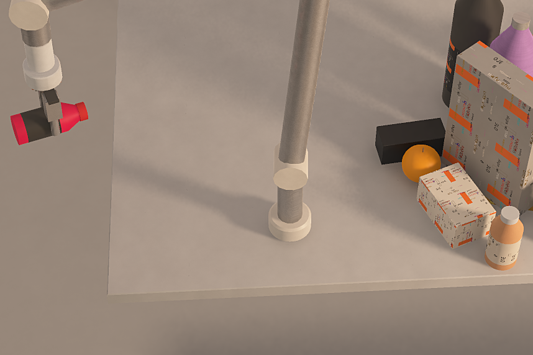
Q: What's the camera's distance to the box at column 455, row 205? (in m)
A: 2.13 meters.
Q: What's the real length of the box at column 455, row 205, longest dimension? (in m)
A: 0.14 meters.
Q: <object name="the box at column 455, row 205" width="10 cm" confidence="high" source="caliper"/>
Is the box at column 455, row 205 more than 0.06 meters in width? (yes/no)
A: Yes.
